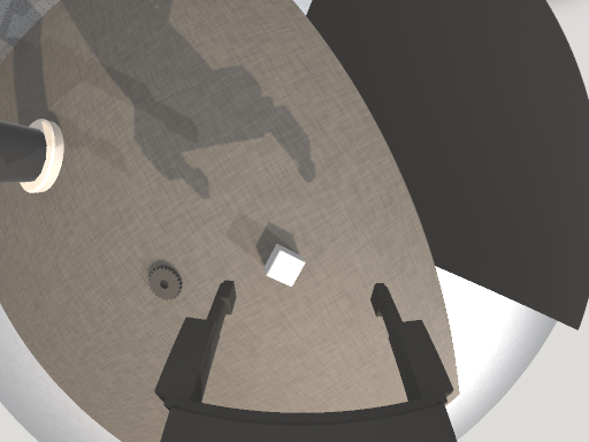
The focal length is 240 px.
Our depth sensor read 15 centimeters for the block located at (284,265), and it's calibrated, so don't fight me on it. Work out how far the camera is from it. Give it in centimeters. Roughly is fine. 15 centimeters.
